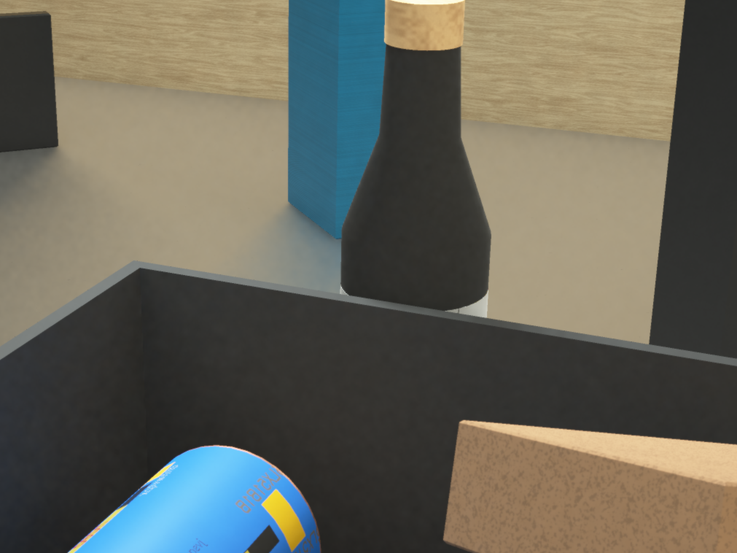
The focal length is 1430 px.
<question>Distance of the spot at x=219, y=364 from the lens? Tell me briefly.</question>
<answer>Measured from the camera, the spot at x=219, y=364 is 58cm away.</answer>
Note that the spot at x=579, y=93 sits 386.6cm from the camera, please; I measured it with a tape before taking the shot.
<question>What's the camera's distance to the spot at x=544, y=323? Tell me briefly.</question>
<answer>The distance between the lens and the spot at x=544, y=323 is 263.9cm.</answer>
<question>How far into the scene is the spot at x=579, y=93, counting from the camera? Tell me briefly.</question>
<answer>The camera is separated from the spot at x=579, y=93 by 386.6cm.</answer>
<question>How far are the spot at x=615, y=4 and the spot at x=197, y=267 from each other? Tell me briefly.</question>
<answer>Straight-line distance, the spot at x=615, y=4 to the spot at x=197, y=267: 150cm.</answer>
